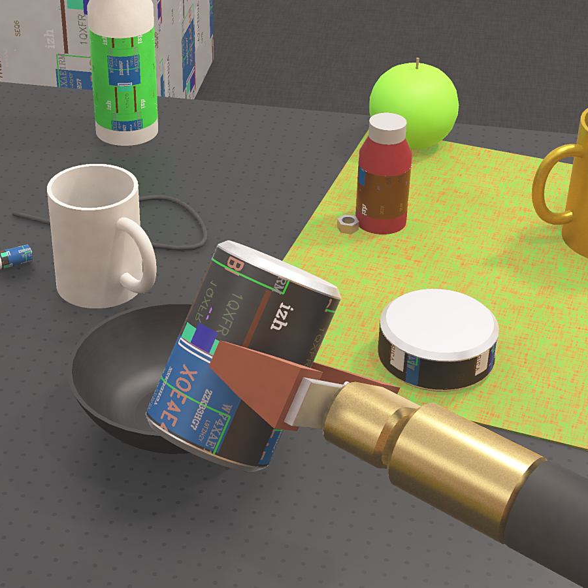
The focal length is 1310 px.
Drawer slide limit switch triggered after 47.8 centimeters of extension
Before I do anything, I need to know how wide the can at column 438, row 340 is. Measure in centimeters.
Looks like 8.3 centimeters.
